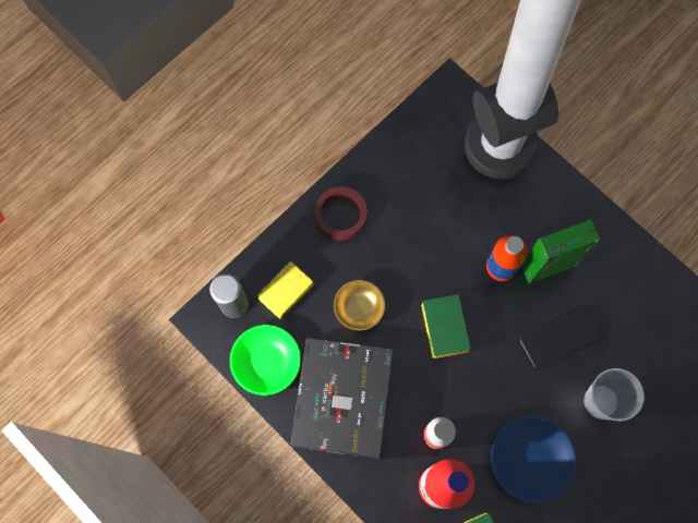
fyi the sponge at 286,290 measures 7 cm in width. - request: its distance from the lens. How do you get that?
Actual size = 7.0 cm (your figure)
Edge pixels: (274, 278), (297, 301)
Apparent size = √((297 − 274)² + (301 − 278)²) = 33 px
Focal length ≈ 920 px
Distance = focal length × actual size ÷ apparent size = 920 × 7.0 ÷ 33 = 195.2 cm
